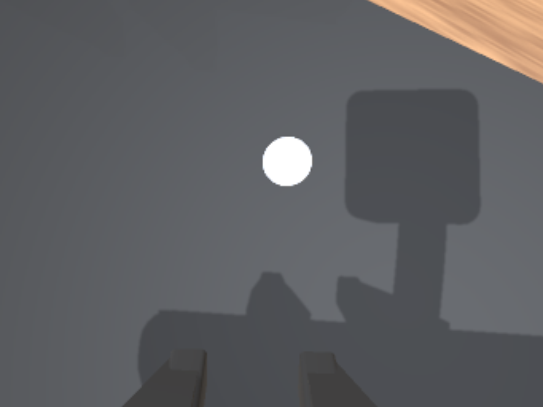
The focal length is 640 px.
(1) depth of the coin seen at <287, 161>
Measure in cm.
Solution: 27.5
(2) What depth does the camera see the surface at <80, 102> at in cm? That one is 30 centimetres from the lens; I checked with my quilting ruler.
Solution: 30
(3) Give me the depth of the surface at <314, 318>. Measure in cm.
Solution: 26.6
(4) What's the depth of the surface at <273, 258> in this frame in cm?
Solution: 27.3
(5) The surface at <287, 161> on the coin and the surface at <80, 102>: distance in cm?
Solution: 10.5
